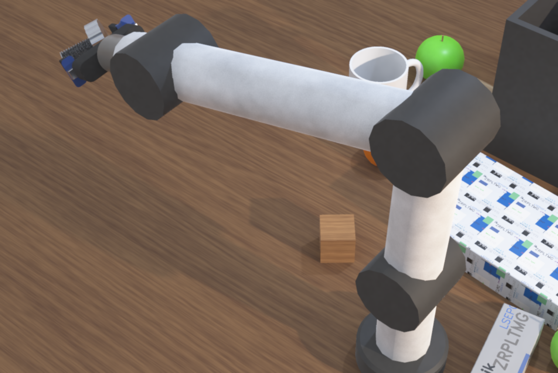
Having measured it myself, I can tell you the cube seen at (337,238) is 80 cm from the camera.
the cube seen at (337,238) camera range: 80 cm
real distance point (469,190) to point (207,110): 30 cm
